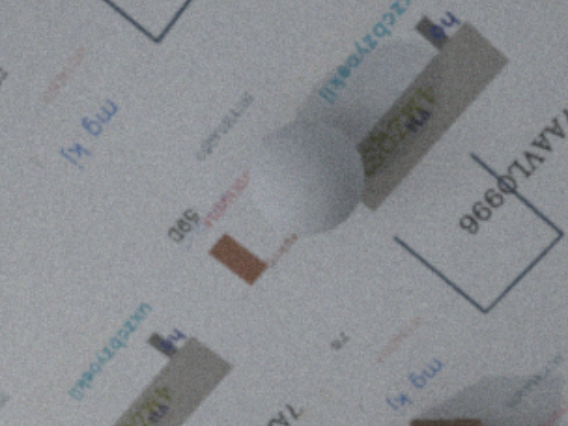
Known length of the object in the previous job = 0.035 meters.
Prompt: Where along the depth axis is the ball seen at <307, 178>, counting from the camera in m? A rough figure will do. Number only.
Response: 0.22

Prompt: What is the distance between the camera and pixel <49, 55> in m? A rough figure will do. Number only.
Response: 0.25

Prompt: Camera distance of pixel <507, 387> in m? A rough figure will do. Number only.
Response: 0.27

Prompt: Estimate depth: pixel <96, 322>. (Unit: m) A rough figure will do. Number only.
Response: 0.28

